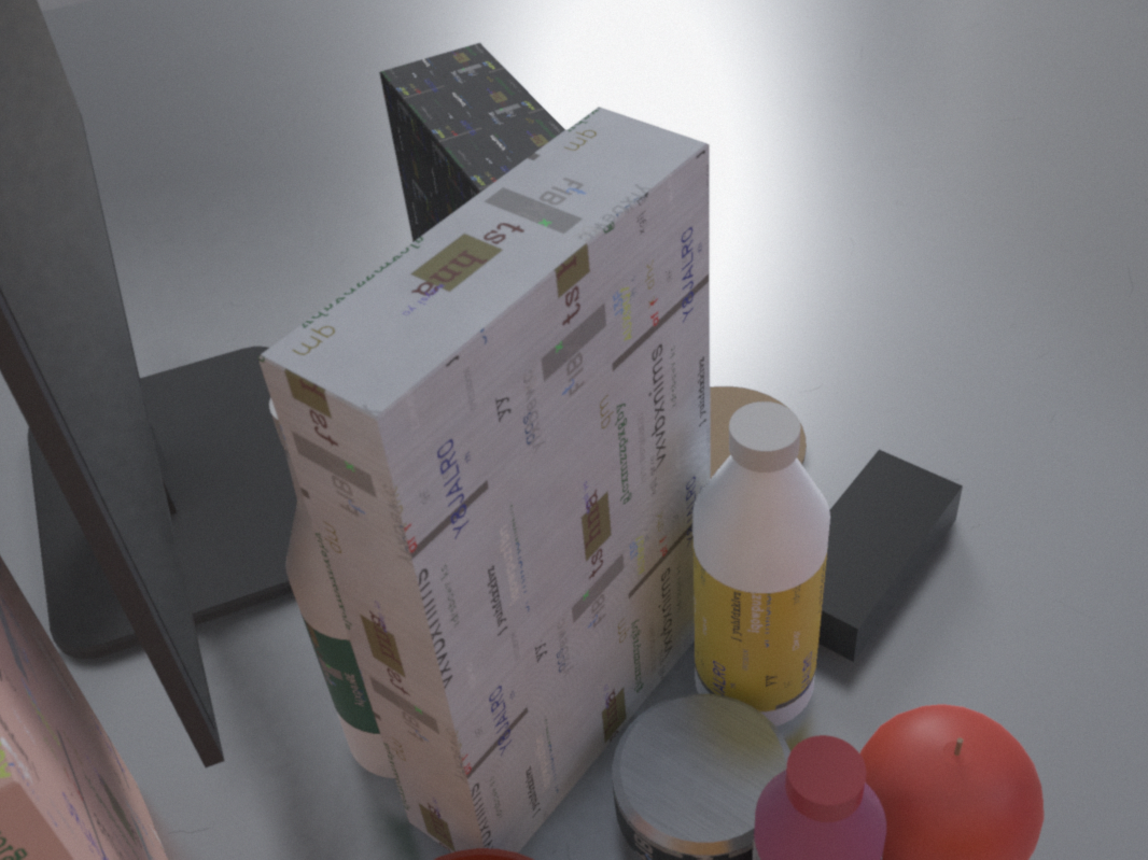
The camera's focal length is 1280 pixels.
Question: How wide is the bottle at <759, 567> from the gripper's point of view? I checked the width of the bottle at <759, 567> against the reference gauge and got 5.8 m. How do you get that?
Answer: 5.8 m can't be right, so I'll go by the picture.
Depth ≈ 57.9 cm
Edges: (694, 556), (824, 568)
Apparent span = √((824 - 694)² + (568 - 556)²) = 131 px
Actual span = depth × apparent span / focal length = 57.9 × 131 / 1280 = 5.9 cm
